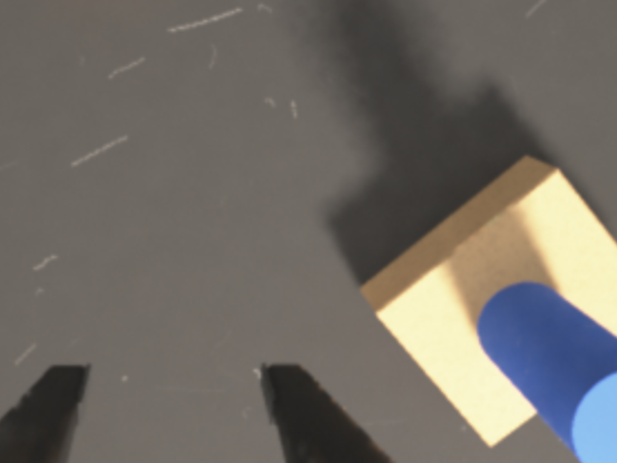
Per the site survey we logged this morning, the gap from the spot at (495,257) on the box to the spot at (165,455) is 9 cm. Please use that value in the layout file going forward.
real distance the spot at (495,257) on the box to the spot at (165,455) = 9 cm
